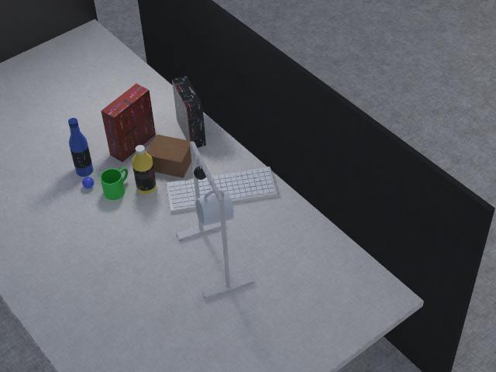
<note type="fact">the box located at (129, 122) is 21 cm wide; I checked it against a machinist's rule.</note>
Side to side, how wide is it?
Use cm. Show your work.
Physical size = 21.0 cm, as given
There's nothing to calculate: the width is 21.0 cm.
